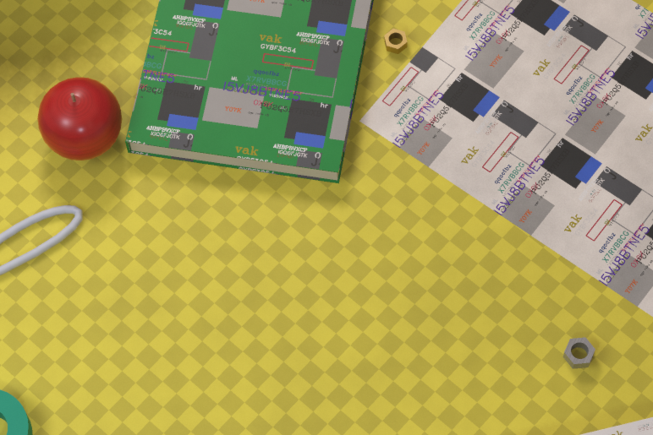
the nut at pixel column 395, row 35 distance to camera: 5 ft
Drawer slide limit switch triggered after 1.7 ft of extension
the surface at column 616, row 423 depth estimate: 5 ft
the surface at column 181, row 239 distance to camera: 5 ft
